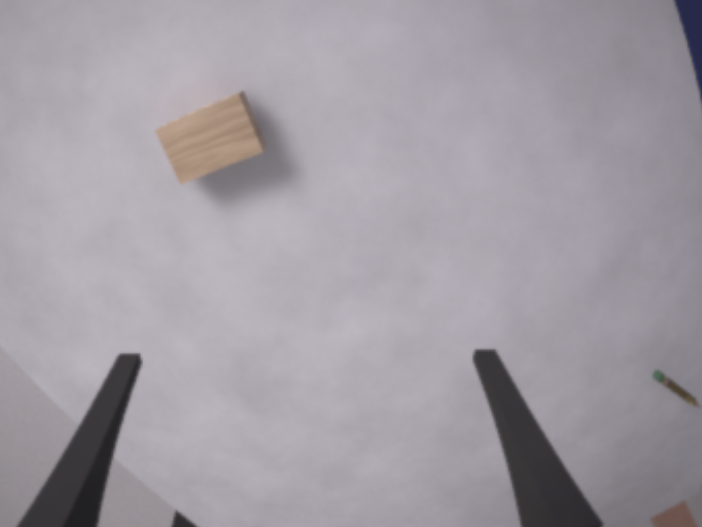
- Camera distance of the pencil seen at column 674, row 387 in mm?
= 329
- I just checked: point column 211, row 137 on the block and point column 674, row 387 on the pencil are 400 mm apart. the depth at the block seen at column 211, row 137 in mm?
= 224
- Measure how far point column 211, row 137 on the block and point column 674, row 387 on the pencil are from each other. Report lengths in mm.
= 400
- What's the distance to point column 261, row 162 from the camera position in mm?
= 248
